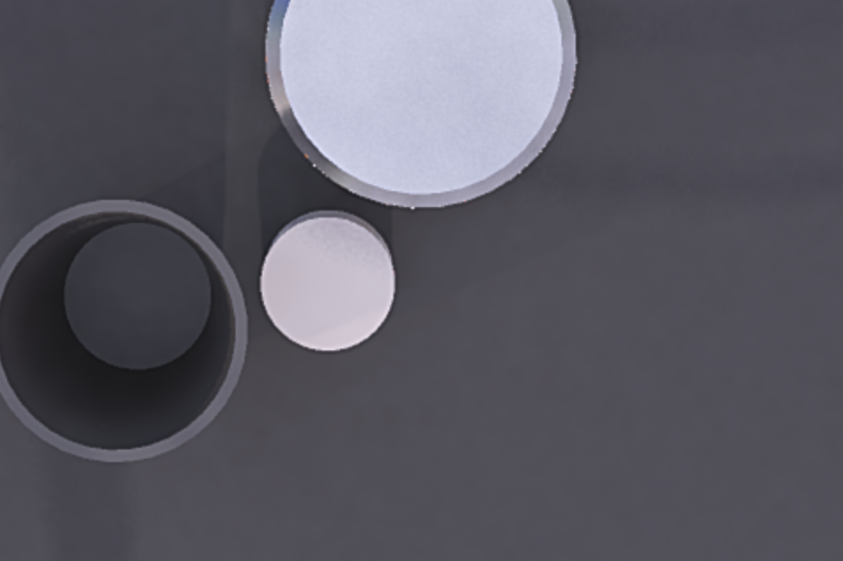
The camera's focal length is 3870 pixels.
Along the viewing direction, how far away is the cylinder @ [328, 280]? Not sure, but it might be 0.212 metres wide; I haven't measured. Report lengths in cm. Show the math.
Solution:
Actual span ~ 3.6 cm
Endpoints: (261, 280), (394, 280)
Span in pixels = 394 - 261 = 133 px
Depth = focal length * actual span / span in pixels = 3870 * 3.6 / 133 = 104.8 cm
